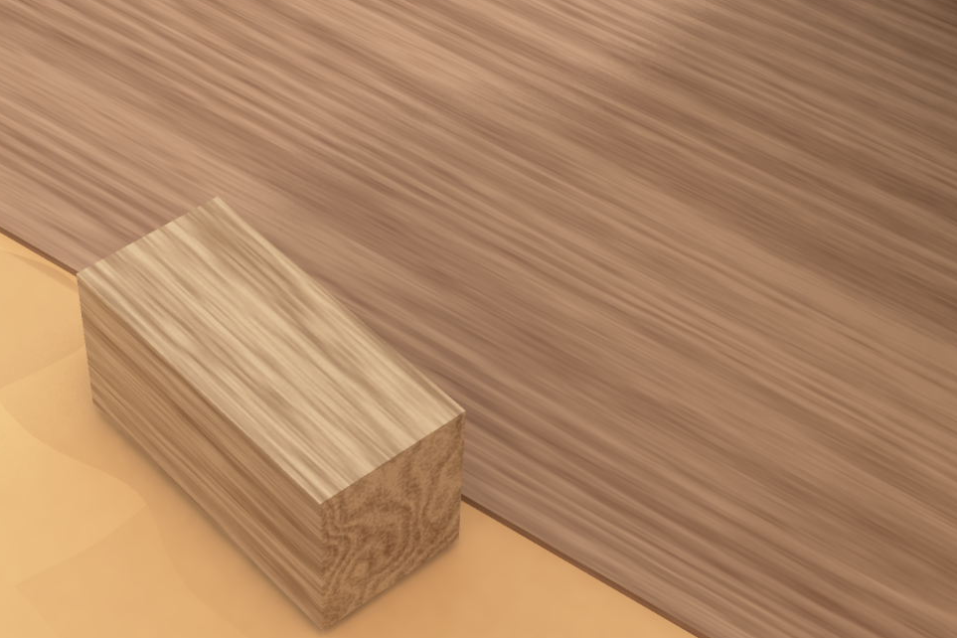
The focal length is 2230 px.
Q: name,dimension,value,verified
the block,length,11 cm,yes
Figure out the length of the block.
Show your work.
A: True size ≈ 11.0 cm, as given
No estimate is needed, so the answer is 11.0 cm.
